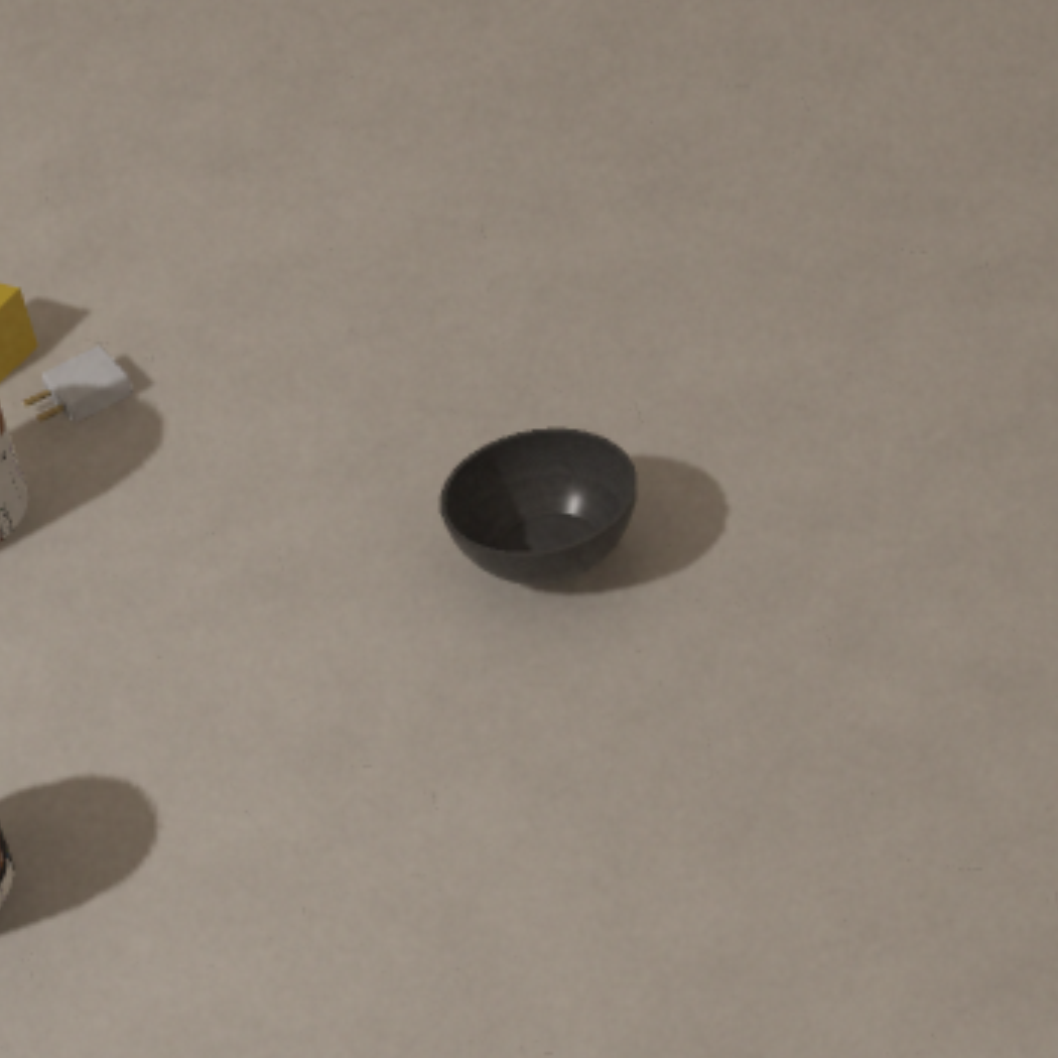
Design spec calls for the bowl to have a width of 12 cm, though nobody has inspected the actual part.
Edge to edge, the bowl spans 10 cm.
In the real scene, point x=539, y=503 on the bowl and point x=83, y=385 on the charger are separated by 30 cm, point to point.
